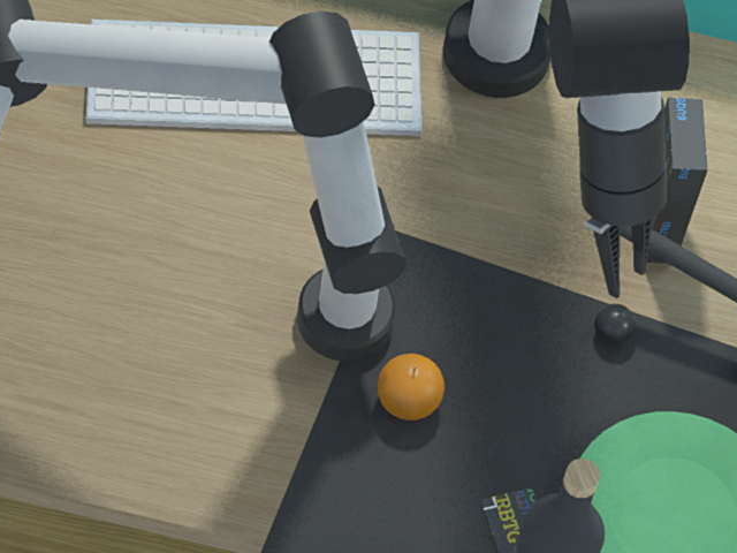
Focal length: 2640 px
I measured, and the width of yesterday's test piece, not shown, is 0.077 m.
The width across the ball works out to 0.04 m.
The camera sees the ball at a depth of 2.7 m.
